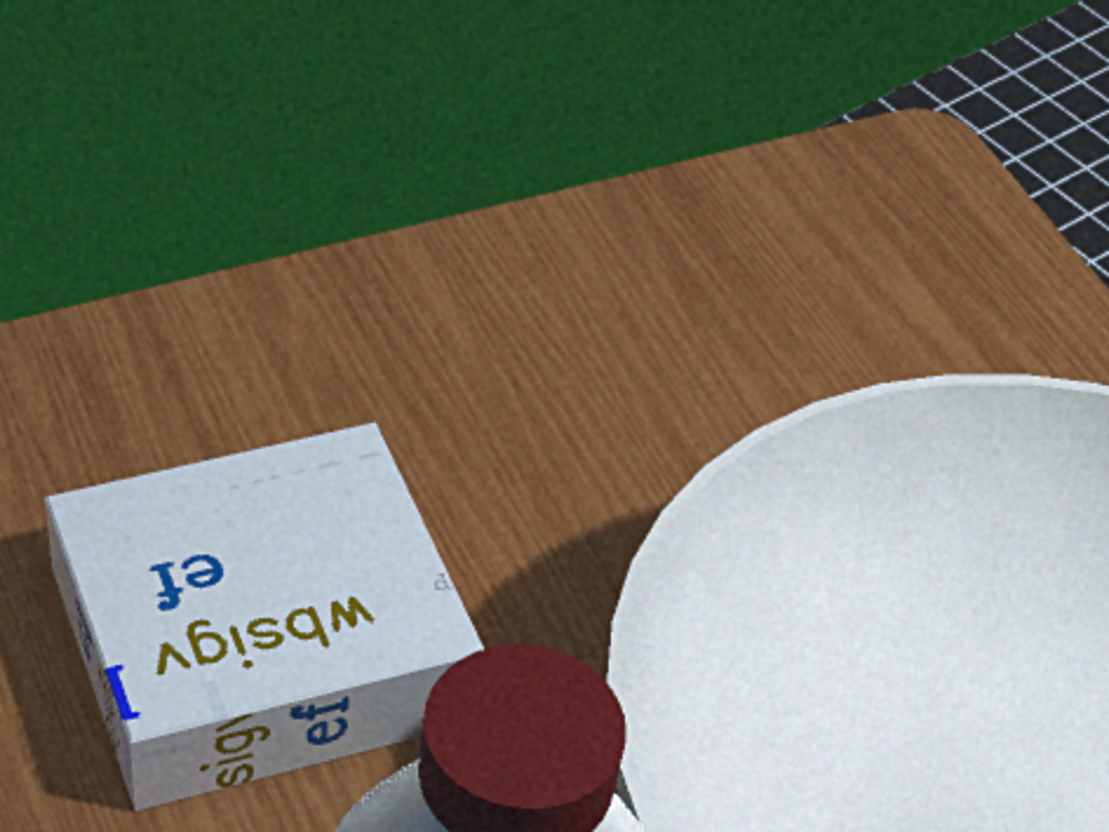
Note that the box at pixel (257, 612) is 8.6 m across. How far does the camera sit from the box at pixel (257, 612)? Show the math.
8.6 m can't be right, so I'll go by the picture.
Real size ≈ 8.6 cm
Opposite edges: (82, 656), (439, 562)
Apparent size = √((439 - 82)² + (656 - 562)²) = 369 px
Focal length ≈ 2170 px
Distance = focal length · real size / apparent size = 2170 · 8.6 / 369 = 50.6 cm
